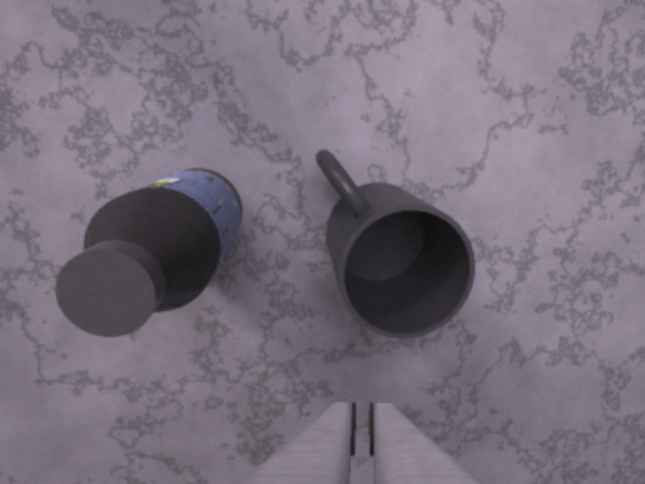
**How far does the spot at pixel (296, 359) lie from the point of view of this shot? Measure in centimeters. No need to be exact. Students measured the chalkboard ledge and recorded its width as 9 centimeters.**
approximately 35 centimeters

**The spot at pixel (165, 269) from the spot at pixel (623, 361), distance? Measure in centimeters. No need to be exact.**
approximately 37 centimeters

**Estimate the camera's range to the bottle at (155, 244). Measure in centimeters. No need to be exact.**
approximately 18 centimeters

